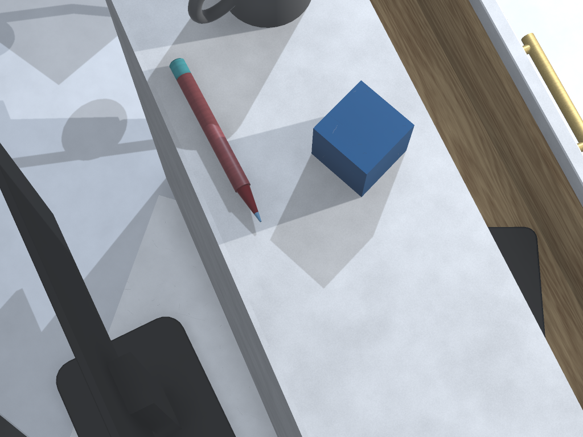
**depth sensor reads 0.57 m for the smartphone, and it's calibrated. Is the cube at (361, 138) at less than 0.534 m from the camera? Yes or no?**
No.

